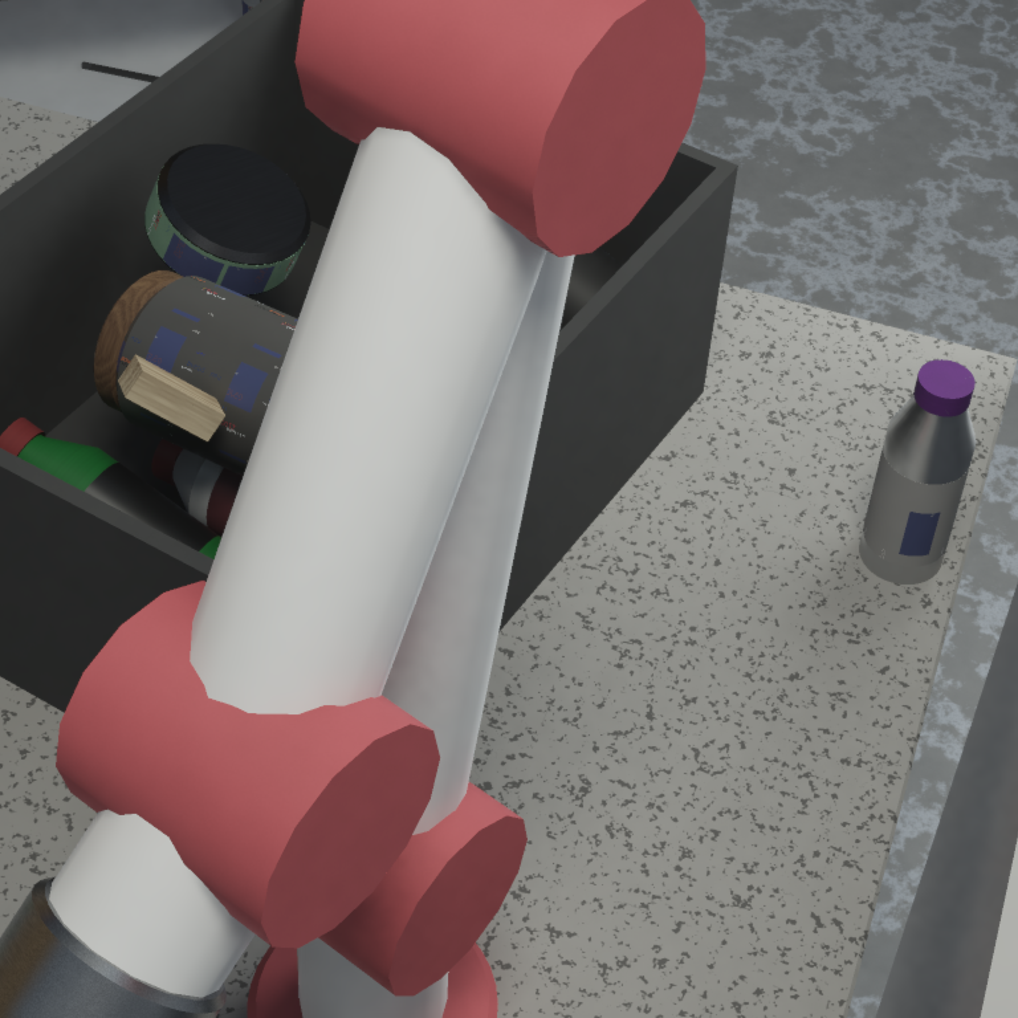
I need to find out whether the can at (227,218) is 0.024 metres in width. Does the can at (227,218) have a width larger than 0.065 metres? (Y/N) Y
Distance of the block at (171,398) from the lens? 1.039 metres
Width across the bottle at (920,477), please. 0.046 metres
